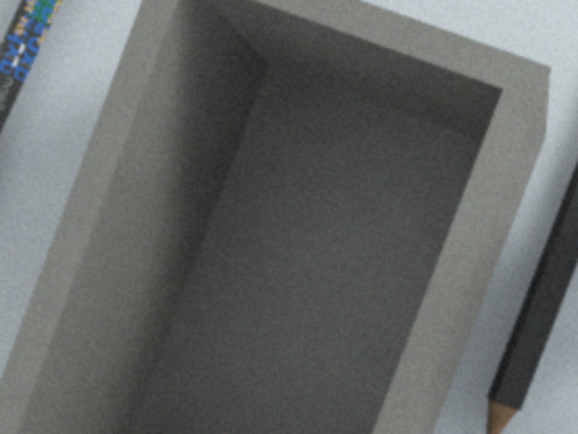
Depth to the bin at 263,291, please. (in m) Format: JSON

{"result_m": 0.313}

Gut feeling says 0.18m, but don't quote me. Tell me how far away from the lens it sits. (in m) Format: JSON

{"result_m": 0.313}

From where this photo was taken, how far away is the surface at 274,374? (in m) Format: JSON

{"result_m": 0.31}

